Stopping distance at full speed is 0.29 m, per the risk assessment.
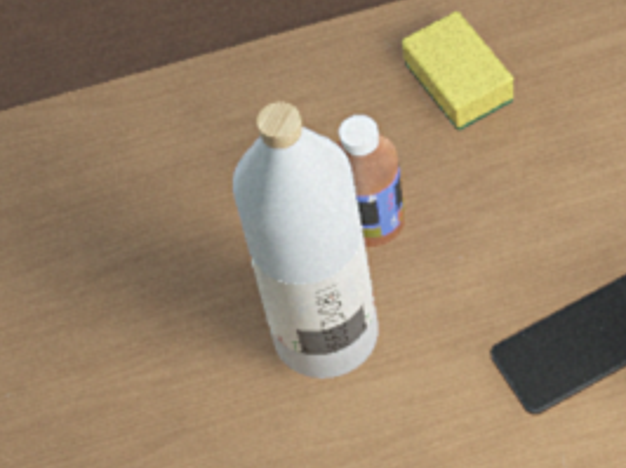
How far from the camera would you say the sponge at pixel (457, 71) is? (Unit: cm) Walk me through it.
Real size ≈ 9.9 cm
Endpoints: (425, 29), (491, 112)
Size in the image = √((491 - 425)² + (112 - 29)²) = 106 px
Focal length ≈ 1920 px
Depth = focal length × real size / size in the image = 1920 × 9.9 / 106 = 179.3 cm
